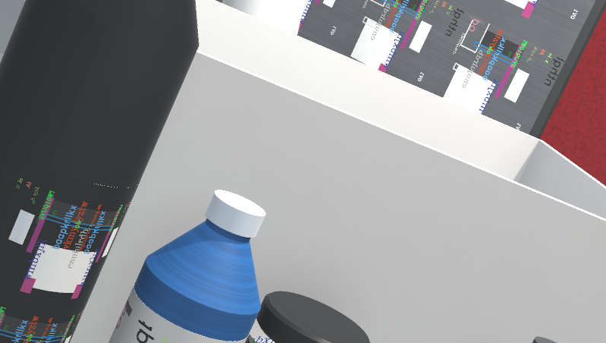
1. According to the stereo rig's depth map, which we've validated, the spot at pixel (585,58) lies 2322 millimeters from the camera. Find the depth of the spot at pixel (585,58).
2322 millimeters.
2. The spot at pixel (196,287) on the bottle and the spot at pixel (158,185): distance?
101 millimeters.
